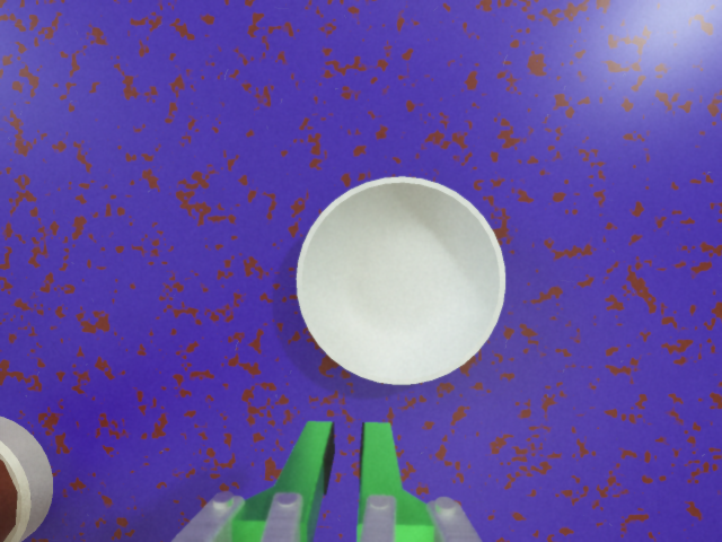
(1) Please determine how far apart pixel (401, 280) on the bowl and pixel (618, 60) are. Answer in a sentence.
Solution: I'd say 175 mm.
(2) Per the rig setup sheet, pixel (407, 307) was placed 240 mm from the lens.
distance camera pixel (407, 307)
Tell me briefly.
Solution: 240 mm, going by the figure you gave.
